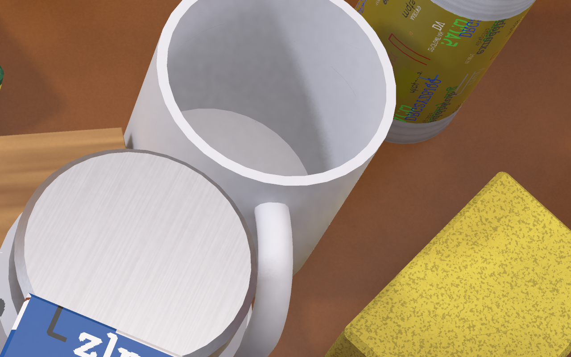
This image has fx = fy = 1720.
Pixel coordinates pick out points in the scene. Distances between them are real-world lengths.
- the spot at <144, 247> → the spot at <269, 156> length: 18.6 cm.
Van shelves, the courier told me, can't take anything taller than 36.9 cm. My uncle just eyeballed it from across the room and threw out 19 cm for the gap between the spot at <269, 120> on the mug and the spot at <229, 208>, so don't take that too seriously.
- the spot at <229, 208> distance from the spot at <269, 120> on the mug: 17.6 cm.
